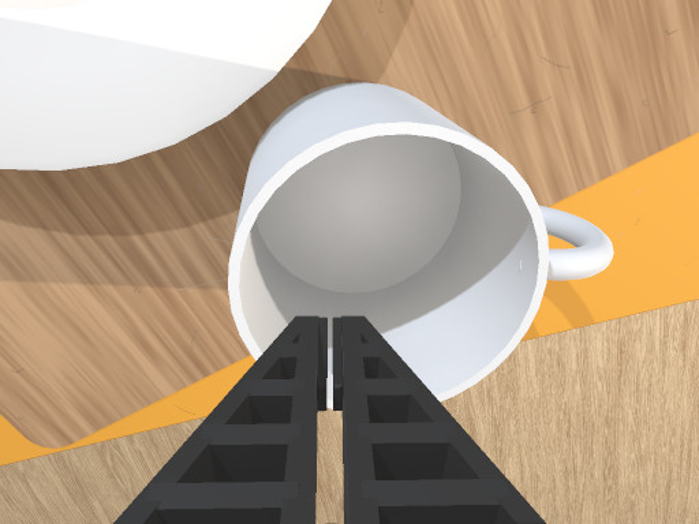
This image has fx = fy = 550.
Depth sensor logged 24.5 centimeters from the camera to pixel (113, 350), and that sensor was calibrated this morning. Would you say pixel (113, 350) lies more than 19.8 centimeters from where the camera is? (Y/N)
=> Y
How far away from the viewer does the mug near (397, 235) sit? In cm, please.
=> roughly 23.3 centimeters
